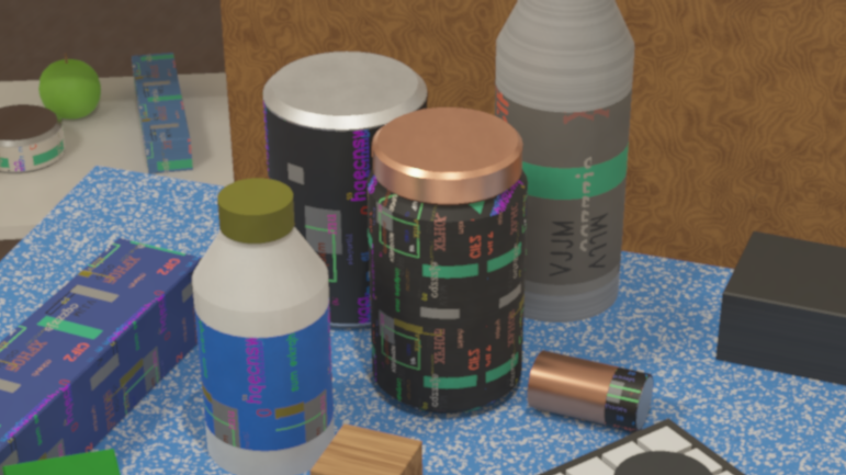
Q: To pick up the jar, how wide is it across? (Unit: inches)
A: The jar measures 2.6 in across.
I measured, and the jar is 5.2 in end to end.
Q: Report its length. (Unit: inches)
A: The span of the jar along its longest direction is 5.2 in.
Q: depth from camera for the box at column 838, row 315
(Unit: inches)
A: The range from the camera to the box at column 838, row 315 is 33.5 in.
